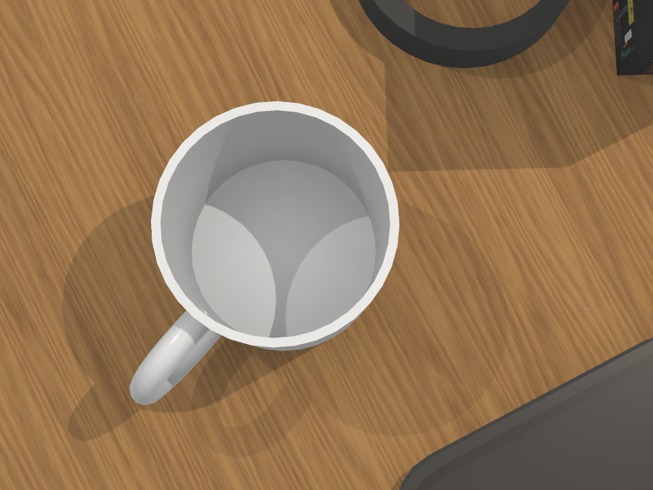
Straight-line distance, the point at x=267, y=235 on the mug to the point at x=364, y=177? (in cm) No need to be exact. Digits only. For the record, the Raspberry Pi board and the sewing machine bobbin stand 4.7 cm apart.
6
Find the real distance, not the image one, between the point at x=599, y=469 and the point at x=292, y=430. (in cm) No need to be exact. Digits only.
12
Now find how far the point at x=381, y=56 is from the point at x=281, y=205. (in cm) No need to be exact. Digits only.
7
